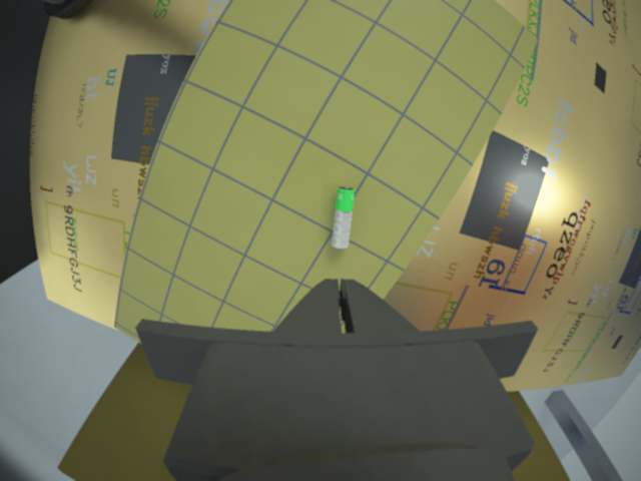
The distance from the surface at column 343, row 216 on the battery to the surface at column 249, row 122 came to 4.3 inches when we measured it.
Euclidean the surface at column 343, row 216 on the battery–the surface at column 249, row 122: 4.3 inches.
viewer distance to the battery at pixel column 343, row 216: 9.3 inches.
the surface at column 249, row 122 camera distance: 8.7 inches.
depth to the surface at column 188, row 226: 10 inches.
